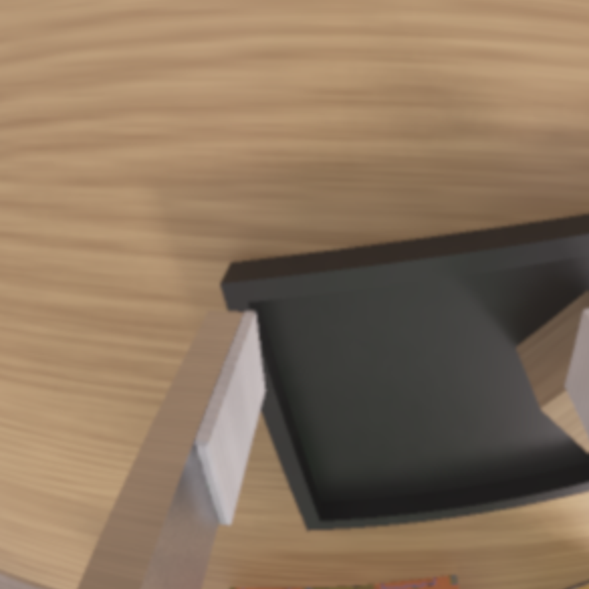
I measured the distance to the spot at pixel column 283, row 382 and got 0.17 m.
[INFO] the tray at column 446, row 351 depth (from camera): 0.16 m.
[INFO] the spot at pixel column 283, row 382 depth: 0.17 m.
